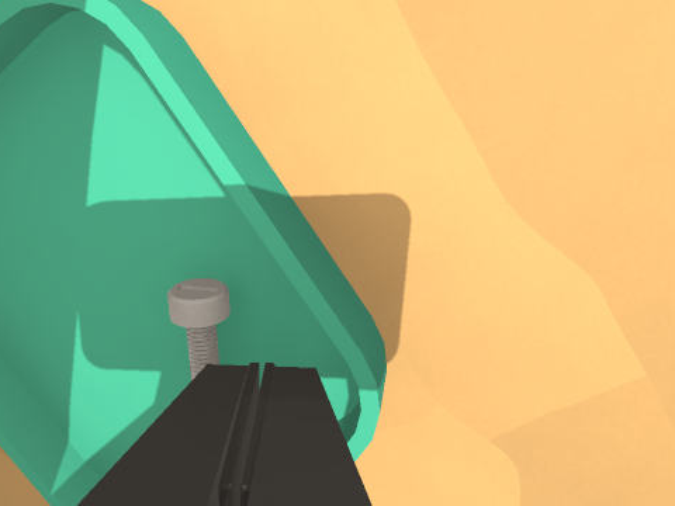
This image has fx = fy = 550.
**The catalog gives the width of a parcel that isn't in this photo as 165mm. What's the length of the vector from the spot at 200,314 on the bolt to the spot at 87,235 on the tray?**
Around 32mm.

